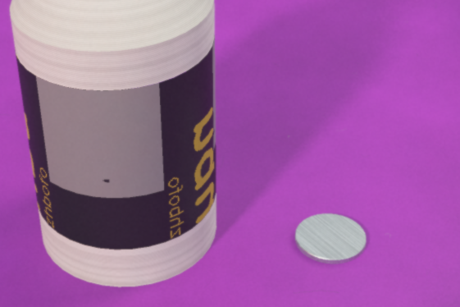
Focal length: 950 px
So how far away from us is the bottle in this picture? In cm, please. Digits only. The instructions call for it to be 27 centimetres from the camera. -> 24.8
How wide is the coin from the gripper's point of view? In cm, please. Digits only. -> 2.2
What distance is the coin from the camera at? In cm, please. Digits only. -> 29.9
